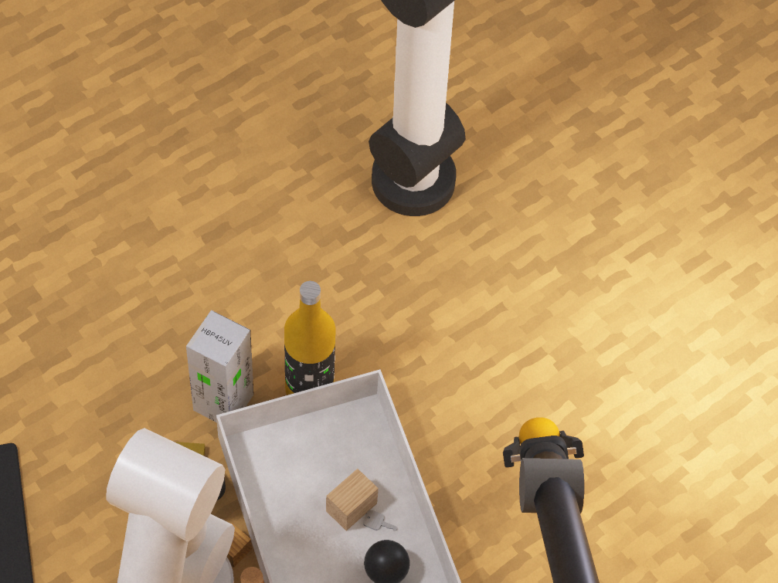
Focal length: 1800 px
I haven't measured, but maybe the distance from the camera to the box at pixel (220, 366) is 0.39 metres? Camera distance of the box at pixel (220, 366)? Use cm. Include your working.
Real size ≈ 9.6 cm
Endpoints: (188, 367), (251, 364)
Size in the image = √((251 - 188)² + (367 - 364)²) = 63 px
Depth = focal length × real size / size in the image = 1800 × 9.6 / 63 = 274.3 cm
